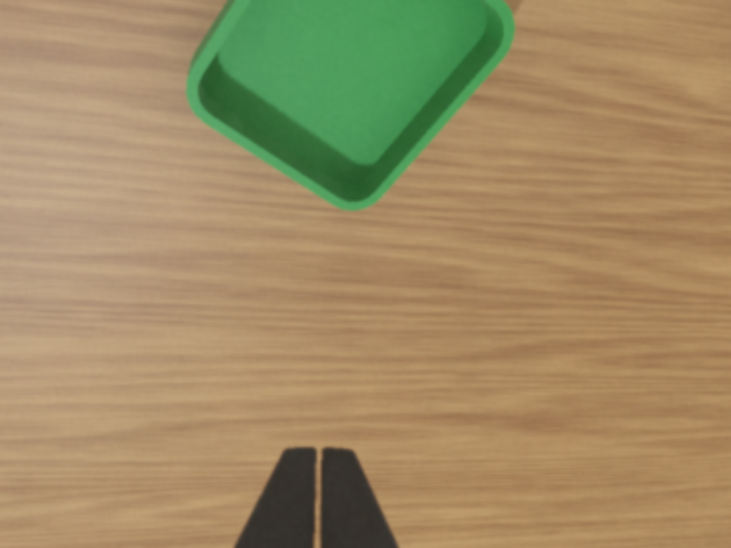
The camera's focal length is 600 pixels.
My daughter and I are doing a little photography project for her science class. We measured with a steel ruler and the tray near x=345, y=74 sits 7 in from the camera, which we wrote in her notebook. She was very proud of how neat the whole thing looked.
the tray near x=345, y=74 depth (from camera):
7 in
